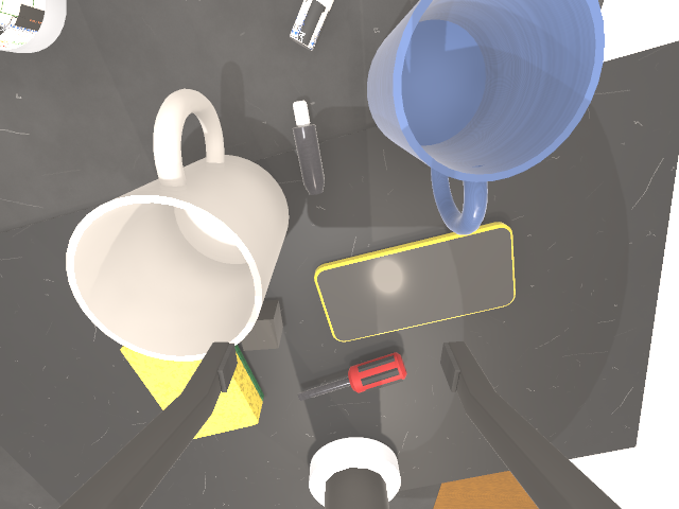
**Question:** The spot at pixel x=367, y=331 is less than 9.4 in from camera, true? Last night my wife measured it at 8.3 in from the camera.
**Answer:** yes

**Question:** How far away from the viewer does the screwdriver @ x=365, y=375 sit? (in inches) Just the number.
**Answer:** 8.4

